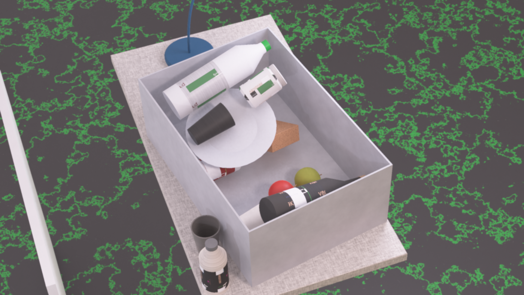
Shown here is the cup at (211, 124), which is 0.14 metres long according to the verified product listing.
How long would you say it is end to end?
The true length of the cup at (211, 124), not its pixel size, is 0.14 metres.
